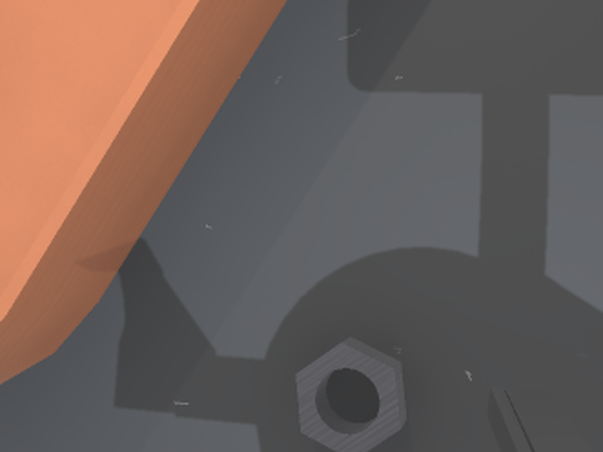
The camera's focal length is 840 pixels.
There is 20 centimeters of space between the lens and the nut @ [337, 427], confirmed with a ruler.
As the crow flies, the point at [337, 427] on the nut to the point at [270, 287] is 4 centimeters.
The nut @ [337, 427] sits 20 centimeters from the camera.
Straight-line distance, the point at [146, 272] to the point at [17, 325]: 4 centimeters.
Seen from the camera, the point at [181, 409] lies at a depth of 22 centimeters.
